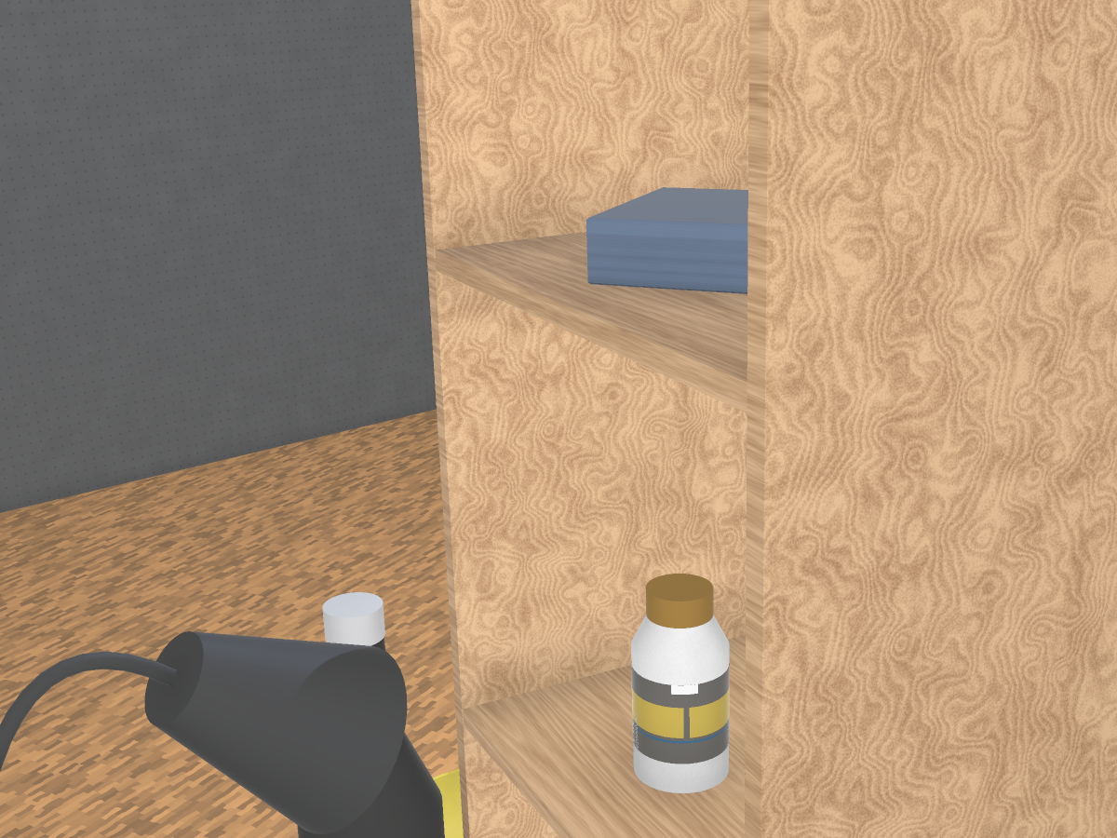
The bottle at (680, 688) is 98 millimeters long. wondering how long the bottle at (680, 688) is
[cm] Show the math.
Physical span = 9.8 cm (your figure)
Answer: 9.8 cm
